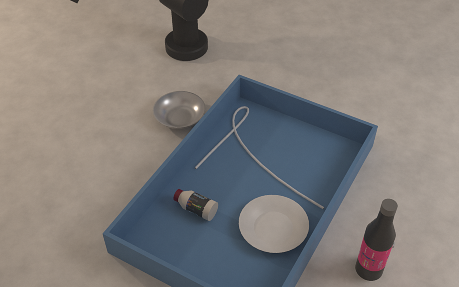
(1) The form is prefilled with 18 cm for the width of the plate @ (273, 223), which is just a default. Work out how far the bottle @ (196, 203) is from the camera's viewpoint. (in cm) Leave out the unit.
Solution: 136
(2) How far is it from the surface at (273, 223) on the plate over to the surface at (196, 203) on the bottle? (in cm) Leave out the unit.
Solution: 18
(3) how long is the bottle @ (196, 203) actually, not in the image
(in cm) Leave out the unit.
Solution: 11
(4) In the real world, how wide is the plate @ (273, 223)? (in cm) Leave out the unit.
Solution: 16
